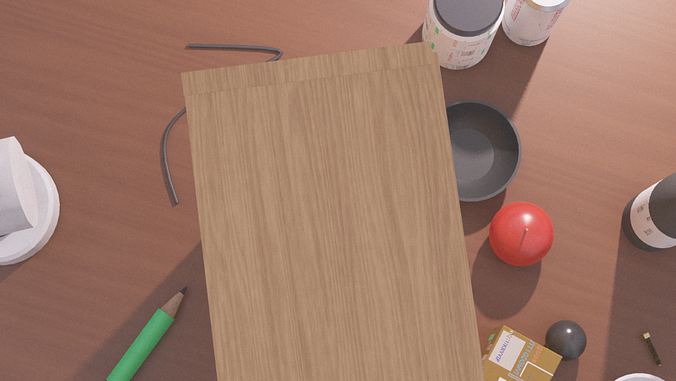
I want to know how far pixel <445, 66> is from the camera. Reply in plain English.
The depth at pixel <445, 66> is 1318 millimeters.

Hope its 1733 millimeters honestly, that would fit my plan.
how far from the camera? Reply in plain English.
The depth of pixel <445, 66> is 1318 millimeters.

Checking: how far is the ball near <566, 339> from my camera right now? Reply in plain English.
Measured from the camera, the ball near <566, 339> is 1251 millimeters away.

